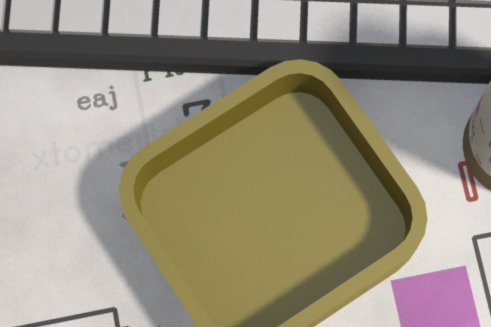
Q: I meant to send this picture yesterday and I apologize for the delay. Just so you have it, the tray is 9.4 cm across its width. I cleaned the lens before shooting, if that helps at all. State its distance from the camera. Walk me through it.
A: Real span = 9.4 cm (your figure)
Endpoints: (166, 278), (380, 135)
Span in pixels = √((380 - 166)² + (278 - 135)²) = 257 px
Focal length ≈ 1090 px
Depth = focal length × real span / span in pixels = 1090 × 9.4 / 257 = 39.9 cm
